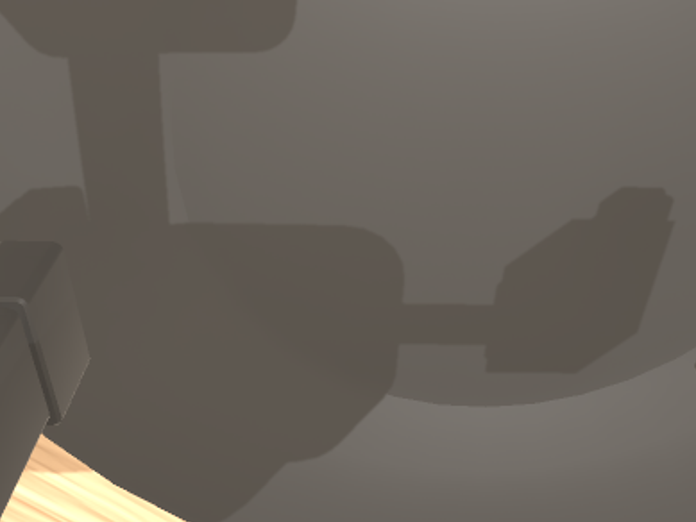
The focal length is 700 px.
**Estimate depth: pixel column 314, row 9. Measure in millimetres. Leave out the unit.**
122

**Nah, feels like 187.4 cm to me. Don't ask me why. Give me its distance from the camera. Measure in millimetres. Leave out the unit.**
122

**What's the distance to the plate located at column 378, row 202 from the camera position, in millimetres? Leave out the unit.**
145

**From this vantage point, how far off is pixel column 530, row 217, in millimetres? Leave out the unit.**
147

